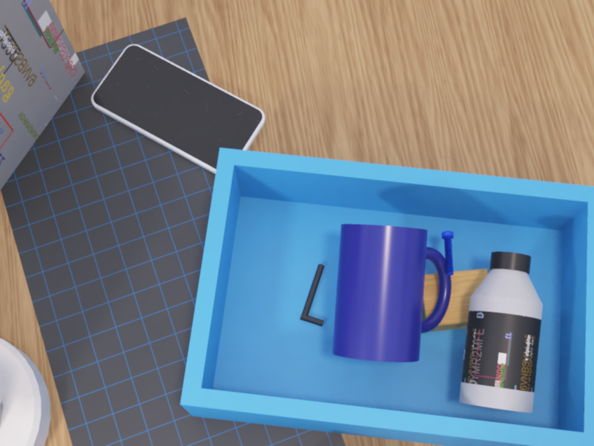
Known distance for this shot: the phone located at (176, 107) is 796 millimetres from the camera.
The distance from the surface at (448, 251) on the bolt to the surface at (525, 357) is 101 millimetres.
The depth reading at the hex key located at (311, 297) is 742 millimetres.
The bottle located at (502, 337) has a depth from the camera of 660 millimetres.
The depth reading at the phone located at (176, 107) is 796 millimetres.
